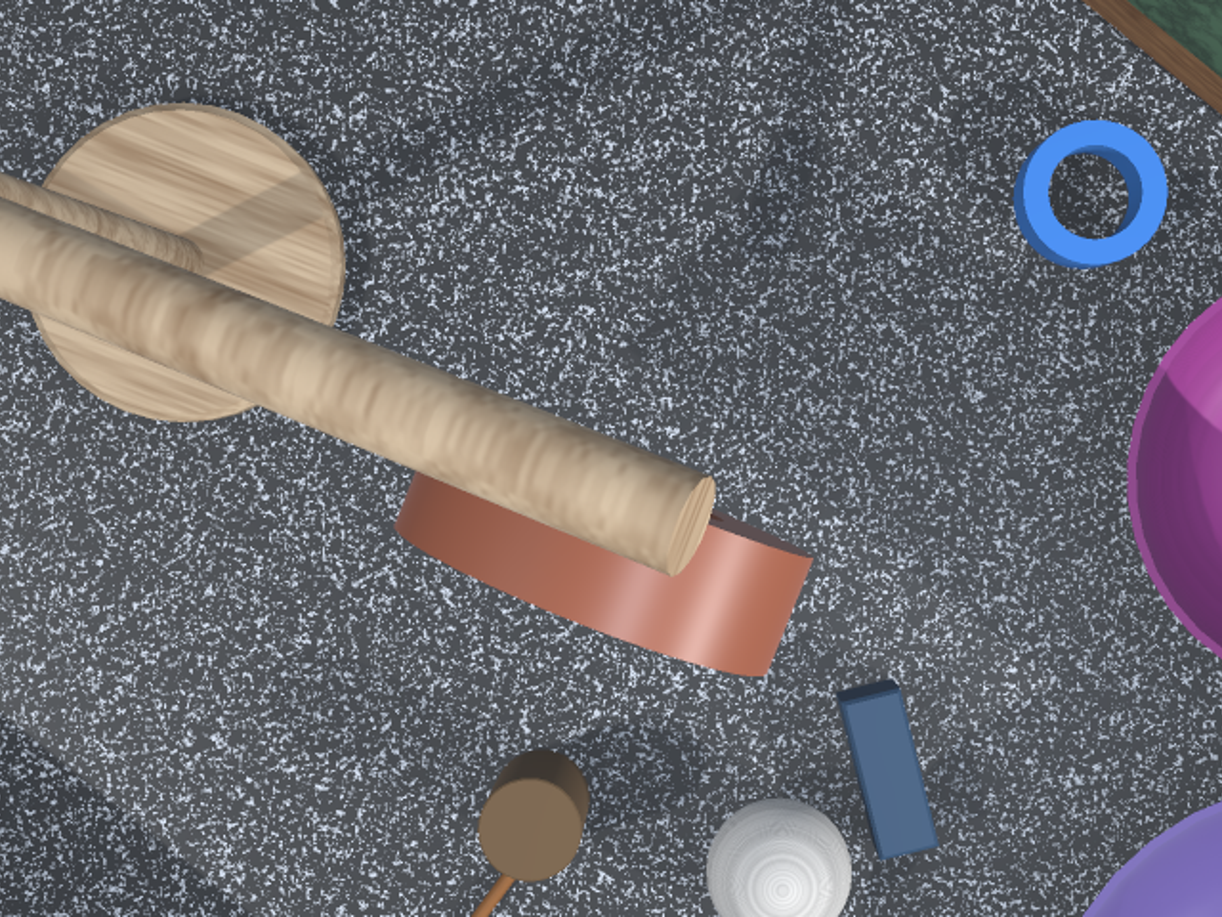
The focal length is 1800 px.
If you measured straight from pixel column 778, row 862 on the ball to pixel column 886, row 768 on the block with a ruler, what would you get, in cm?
Roughly 5.1 centimeters.
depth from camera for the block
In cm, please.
Roughly 61.1 centimeters.
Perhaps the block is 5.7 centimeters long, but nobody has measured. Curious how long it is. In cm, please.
Roughly 5.8 centimeters.
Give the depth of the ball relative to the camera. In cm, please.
Roughly 58.9 centimeters.
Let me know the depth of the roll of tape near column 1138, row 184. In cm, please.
Roughly 61.6 centimeters.
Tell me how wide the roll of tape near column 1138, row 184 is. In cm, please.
Roughly 5.2 centimeters.
